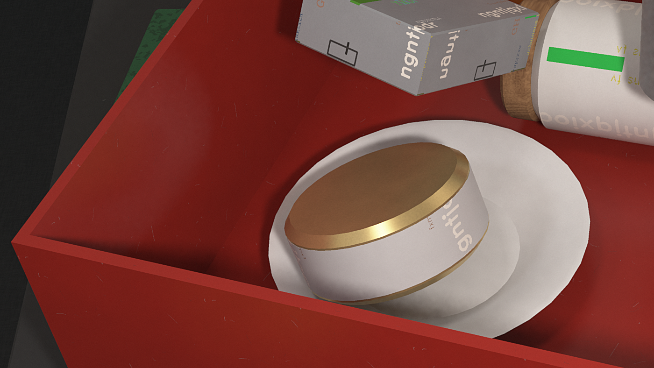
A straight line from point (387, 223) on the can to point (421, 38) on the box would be 8 cm long.
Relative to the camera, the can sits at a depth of 63 cm.
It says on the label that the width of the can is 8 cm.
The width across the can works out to 8 cm.
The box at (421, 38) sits 61 cm from the camera.
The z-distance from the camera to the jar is 67 cm.
